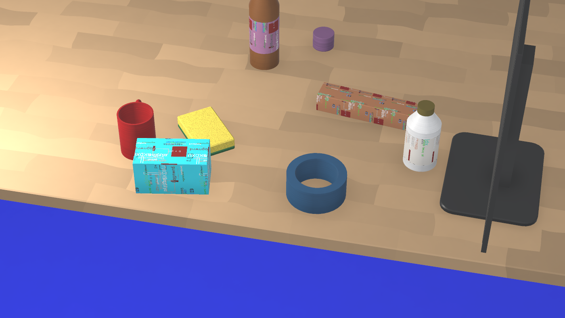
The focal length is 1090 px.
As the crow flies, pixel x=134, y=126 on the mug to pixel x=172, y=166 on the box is 0.12 m.
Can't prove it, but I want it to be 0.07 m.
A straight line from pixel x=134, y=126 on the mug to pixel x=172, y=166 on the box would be 0.12 m long.
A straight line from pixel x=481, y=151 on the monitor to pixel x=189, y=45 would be 0.66 m long.
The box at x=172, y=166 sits 1.89 m from the camera.
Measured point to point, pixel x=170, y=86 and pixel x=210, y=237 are 1.01 m apart.
